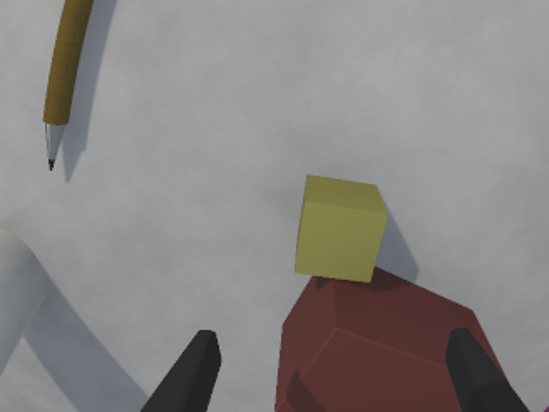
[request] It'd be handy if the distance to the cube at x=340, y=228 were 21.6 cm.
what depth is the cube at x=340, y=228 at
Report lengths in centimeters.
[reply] 16.1 cm
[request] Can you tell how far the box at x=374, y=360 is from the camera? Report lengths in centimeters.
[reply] 14.7 cm
